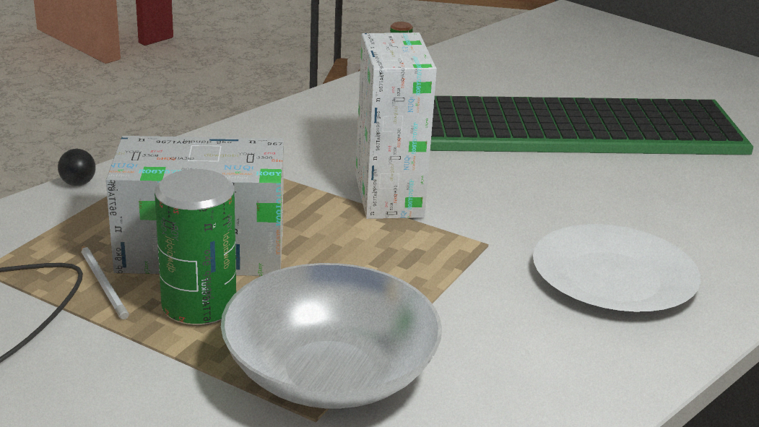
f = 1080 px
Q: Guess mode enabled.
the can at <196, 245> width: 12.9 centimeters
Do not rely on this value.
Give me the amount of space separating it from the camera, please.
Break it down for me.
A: Real size ≈ 6.4 cm
Edges: (158, 248), (235, 246)
Apparent size = √((235 - 158)² + (248 - 246)²) = 77 px
Distance from the camera = focal length × real size / apparent size = 1080 × 6.4 / 77 = 89.8 cm
